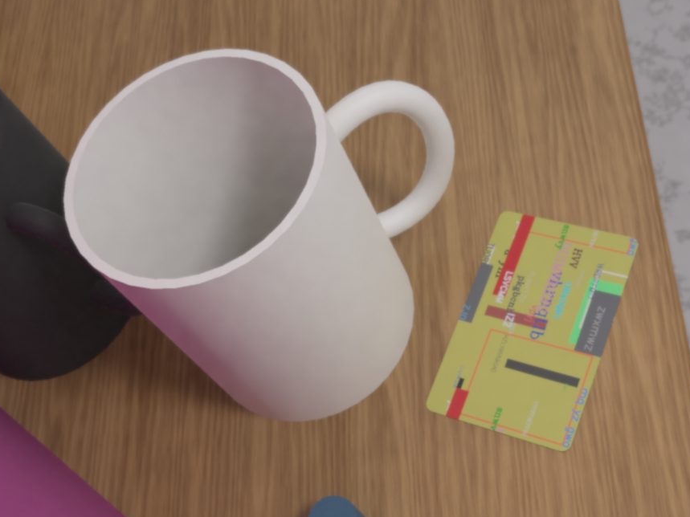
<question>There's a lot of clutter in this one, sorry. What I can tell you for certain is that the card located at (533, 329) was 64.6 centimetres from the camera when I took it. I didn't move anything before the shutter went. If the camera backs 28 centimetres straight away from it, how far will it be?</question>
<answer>92.6 centimetres.</answer>
